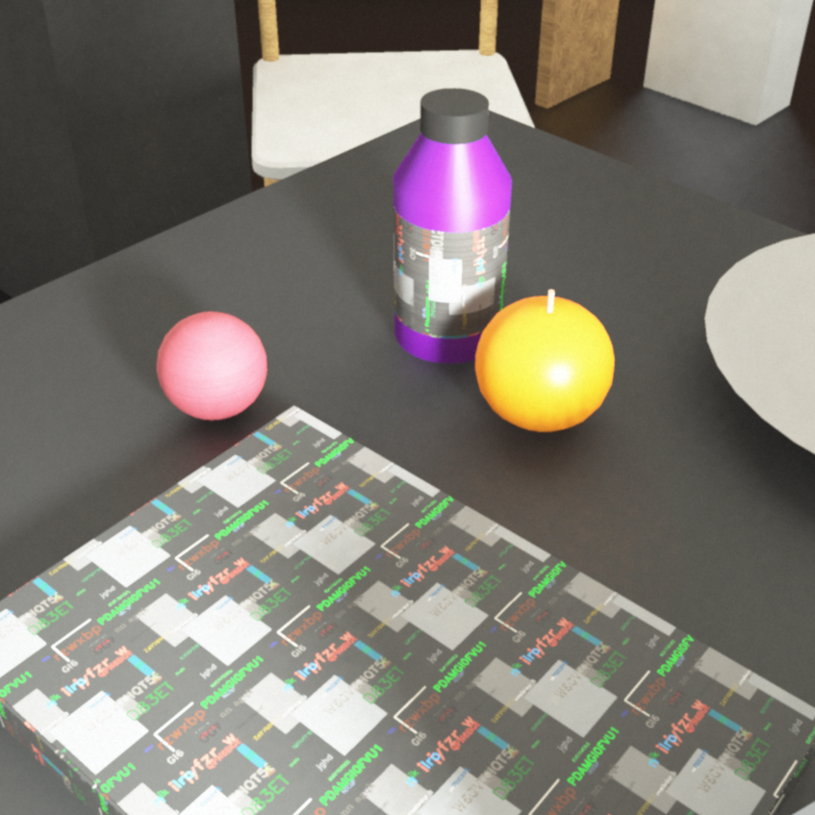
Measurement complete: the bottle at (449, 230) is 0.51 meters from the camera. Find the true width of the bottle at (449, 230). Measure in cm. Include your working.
Distance from the camera = 51.0 cm, as given
Edges: (394, 225), (508, 225)
Apparent size = 508 - 394 = 114 px
Focal length ≈ 1120 px
True size = distance from the camera * apparent size / focal length = 51.0 * 114 / 1120 = 5.2 cm
